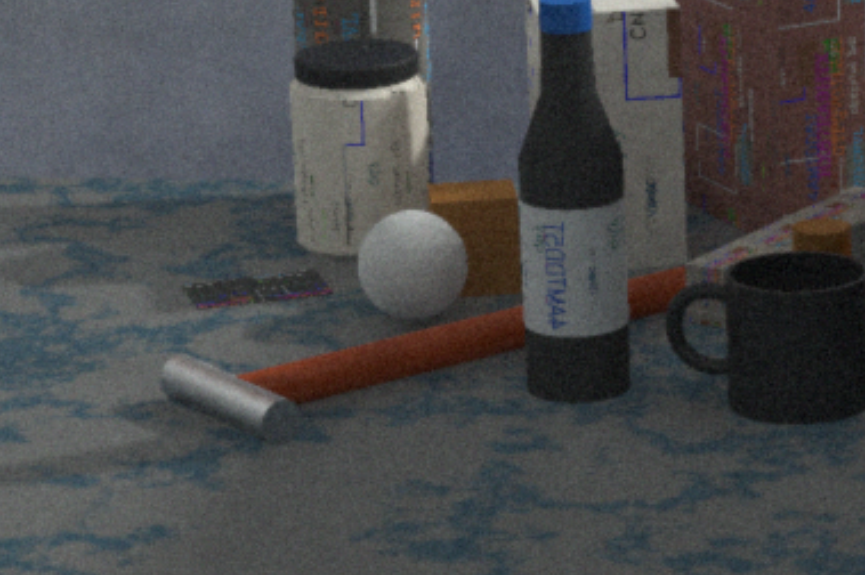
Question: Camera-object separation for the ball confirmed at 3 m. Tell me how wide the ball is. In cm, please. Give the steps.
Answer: Depth ≈ 300.0 cm (given)
Endpoints: (359, 264), (466, 264)
Size in the image = 466 - 359 = 107 px
Focal length ≈ 4400 px
Physical size = depth · size in the image / focal length = 300.0 · 107 / 4400 = 7.3 cm
